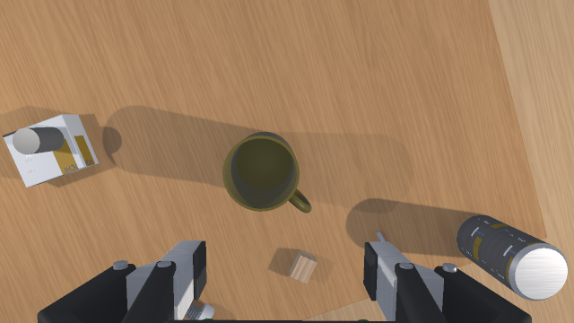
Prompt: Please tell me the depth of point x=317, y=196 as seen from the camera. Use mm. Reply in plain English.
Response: Point x=317, y=196 has a depth from the camera of 491 millimetres.

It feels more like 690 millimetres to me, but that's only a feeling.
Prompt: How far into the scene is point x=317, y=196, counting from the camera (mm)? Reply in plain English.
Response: The distance from the camera to point x=317, y=196 is 491 millimetres.

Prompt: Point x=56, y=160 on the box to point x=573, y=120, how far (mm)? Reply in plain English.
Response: As the crow flies, point x=56, y=160 on the box to point x=573, y=120 is 1707 millimetres.

